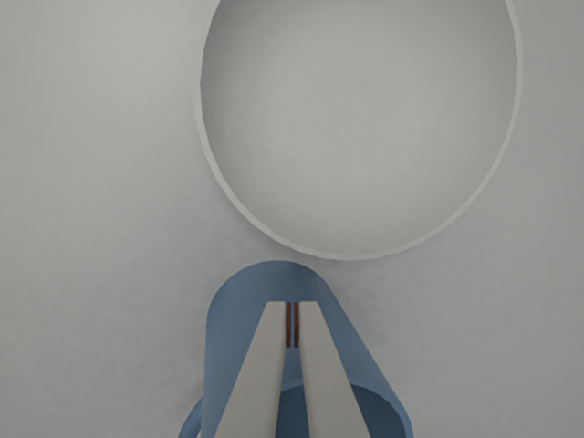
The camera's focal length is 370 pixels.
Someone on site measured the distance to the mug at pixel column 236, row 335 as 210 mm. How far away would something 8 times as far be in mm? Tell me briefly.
That comes to 1680 mm.
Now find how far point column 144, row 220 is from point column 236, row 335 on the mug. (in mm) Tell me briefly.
I get 109 mm.
